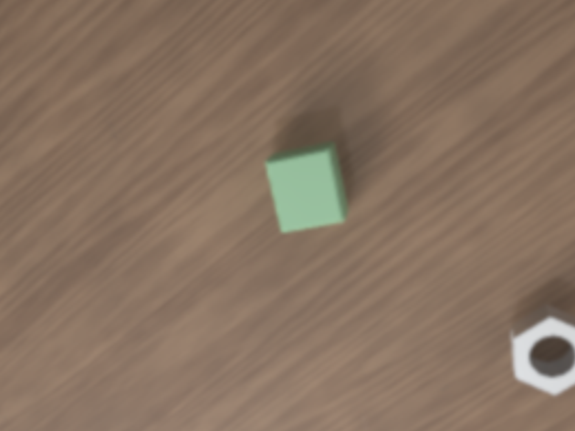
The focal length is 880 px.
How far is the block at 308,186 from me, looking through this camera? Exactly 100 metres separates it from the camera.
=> That 100 metres doesn't fit this picture. I'd estimate 0.382 metres.
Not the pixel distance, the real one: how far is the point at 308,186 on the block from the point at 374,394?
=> 0.113 metres.
